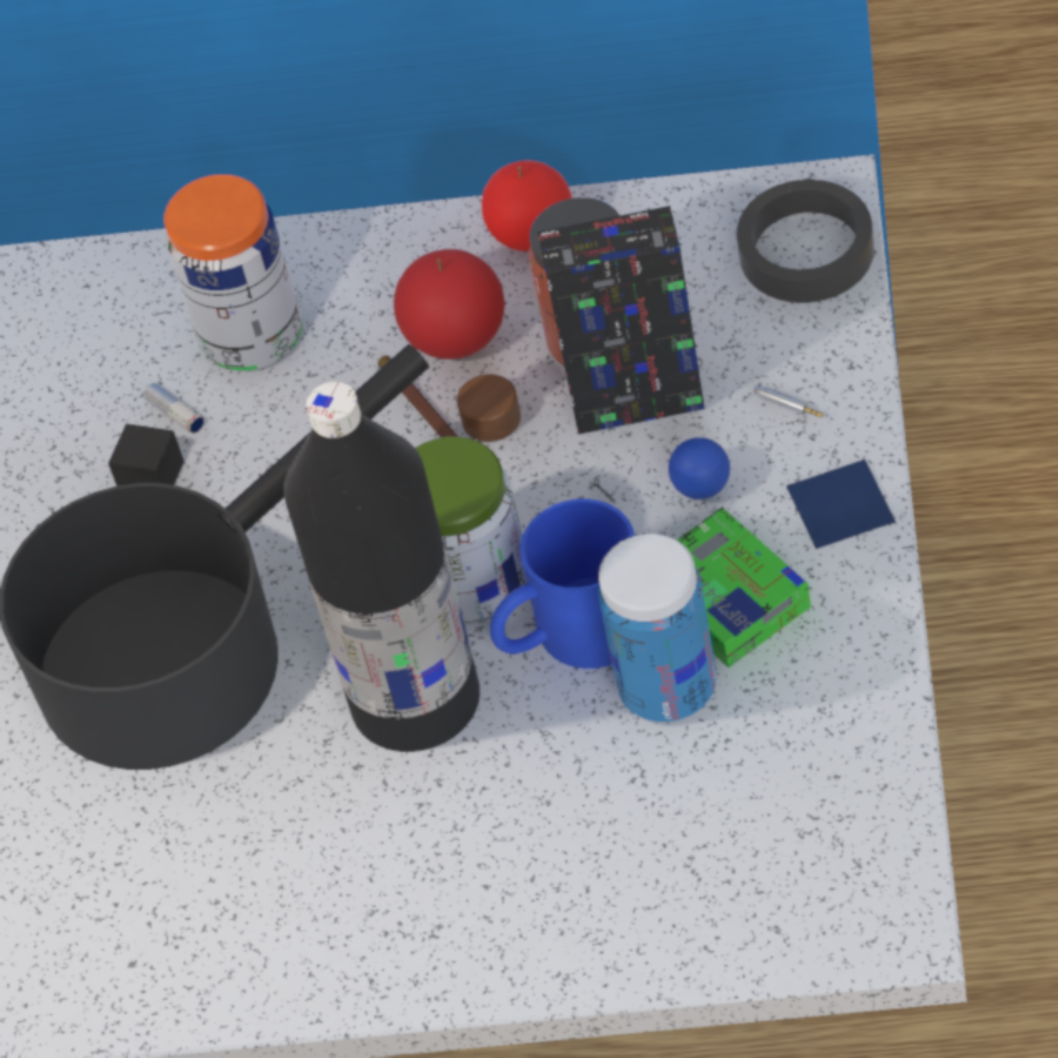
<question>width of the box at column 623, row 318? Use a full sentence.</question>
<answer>In reality, the box at column 623, row 318 is 0.09 m wide.</answer>
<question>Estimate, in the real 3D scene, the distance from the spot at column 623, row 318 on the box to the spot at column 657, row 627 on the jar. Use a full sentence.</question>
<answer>In the real scene, the spot at column 623, row 318 on the box and the spot at column 657, row 627 on the jar are separated by 0.26 m, point to point.</answer>
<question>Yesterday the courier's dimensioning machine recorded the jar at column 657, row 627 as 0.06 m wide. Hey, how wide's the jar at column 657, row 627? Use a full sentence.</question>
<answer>Edge to edge, the jar at column 657, row 627 spans 0.06 m.</answer>
